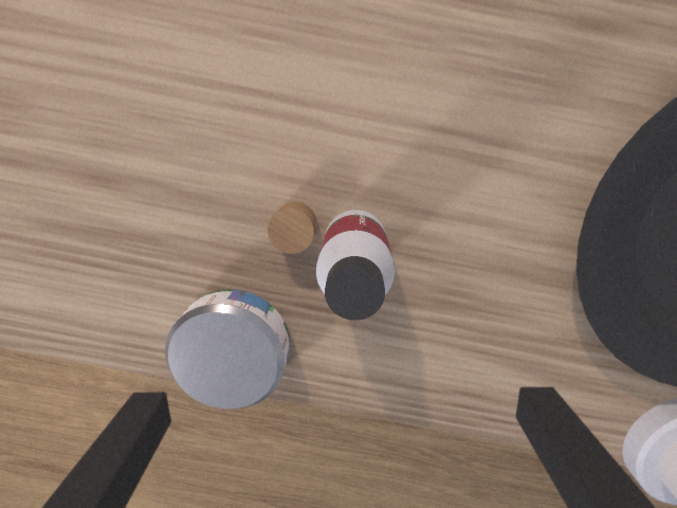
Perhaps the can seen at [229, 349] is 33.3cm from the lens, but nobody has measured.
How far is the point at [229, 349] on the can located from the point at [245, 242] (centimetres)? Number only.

7.6

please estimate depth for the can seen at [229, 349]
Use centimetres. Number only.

28.8

